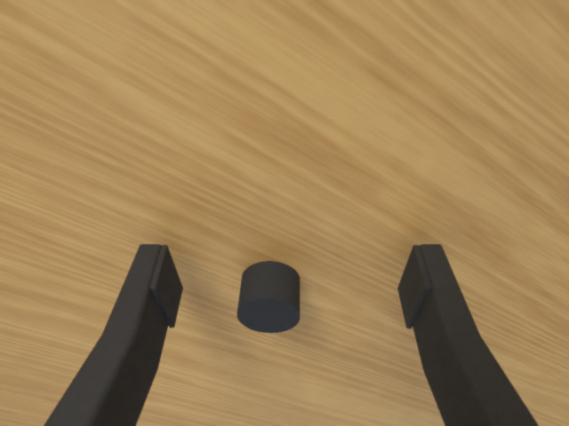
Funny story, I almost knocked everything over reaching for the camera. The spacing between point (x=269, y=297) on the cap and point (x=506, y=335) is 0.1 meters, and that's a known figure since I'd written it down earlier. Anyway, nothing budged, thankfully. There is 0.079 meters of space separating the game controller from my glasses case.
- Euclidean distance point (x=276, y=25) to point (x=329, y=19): 0.01 meters.
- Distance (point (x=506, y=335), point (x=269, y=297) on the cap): 0.1 meters.
